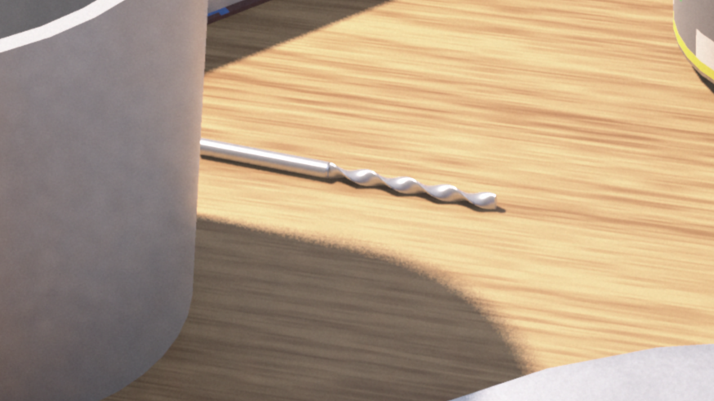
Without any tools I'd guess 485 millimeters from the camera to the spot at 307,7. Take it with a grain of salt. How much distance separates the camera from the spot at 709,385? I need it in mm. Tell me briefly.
The spot at 709,385 sits about 415 millimeters away.
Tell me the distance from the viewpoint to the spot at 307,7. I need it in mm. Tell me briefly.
Its depth is about 521 millimeters.
